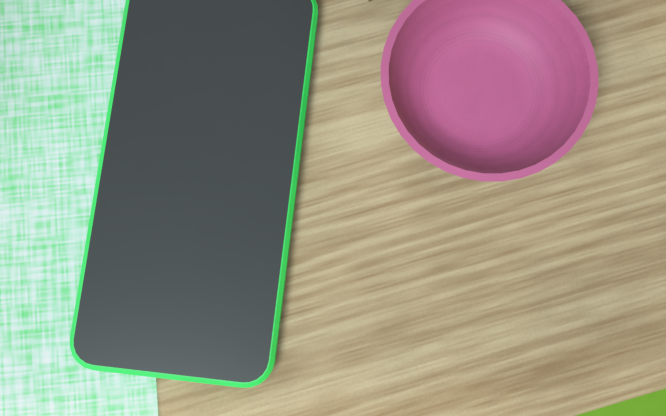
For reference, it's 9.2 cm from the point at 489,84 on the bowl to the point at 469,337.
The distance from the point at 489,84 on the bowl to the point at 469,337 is 9.2 cm.
